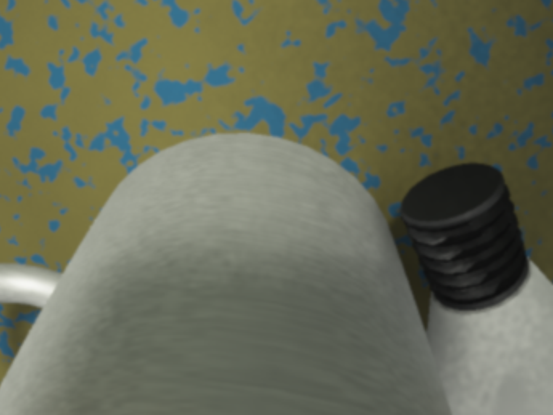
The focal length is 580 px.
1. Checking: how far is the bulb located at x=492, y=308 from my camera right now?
124 millimetres
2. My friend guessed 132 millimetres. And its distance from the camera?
124 millimetres
